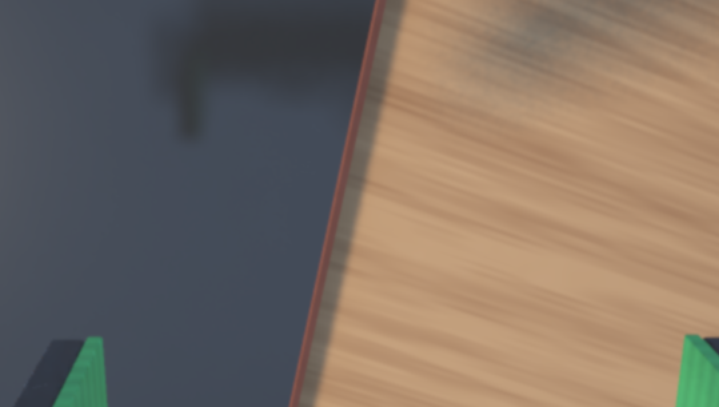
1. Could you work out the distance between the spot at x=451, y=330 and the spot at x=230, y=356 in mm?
45mm
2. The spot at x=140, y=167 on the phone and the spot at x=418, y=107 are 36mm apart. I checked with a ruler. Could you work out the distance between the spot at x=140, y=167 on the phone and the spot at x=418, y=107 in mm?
36mm
